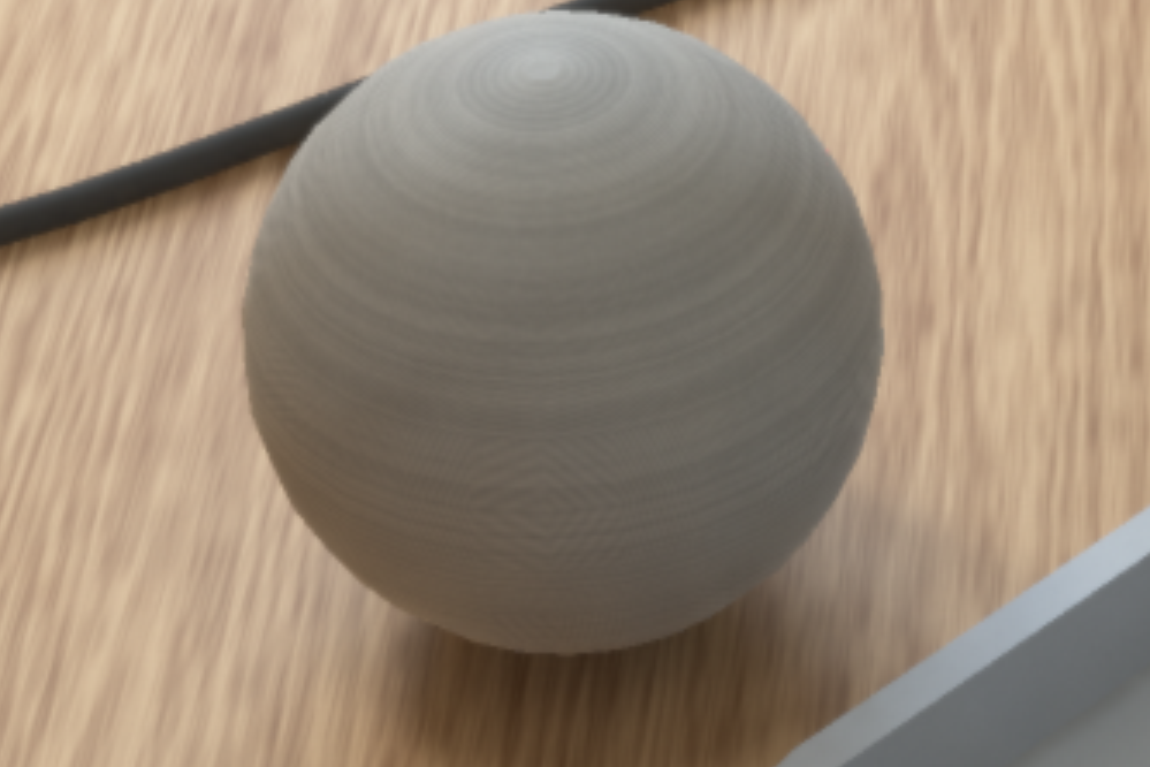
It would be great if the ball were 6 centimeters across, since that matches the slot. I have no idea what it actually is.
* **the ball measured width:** 6.5 centimeters
